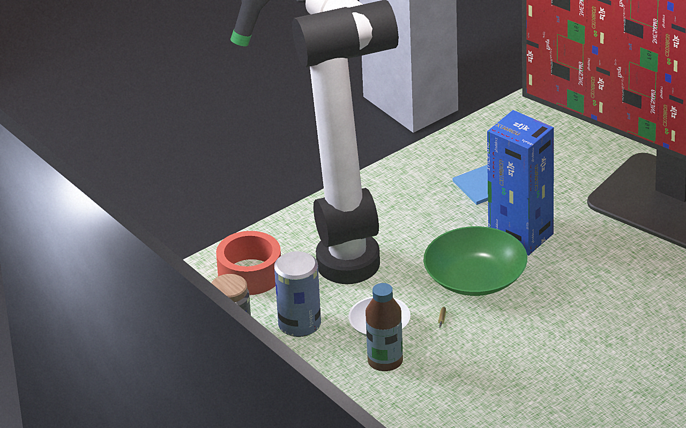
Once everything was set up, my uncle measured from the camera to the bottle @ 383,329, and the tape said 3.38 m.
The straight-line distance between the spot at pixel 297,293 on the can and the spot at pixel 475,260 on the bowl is 0.24 m.
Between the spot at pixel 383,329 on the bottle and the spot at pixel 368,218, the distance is 0.17 m.
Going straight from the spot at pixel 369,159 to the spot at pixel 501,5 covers 0.44 m.
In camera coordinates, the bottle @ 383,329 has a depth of 3.38 m.
